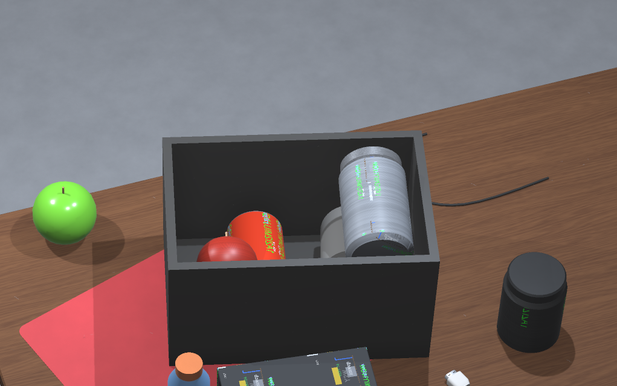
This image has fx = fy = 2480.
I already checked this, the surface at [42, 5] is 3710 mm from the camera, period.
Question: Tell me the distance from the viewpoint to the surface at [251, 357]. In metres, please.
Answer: 2.5 m

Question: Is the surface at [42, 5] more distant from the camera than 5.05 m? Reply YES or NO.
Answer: NO

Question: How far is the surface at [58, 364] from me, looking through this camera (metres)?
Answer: 2.5 m

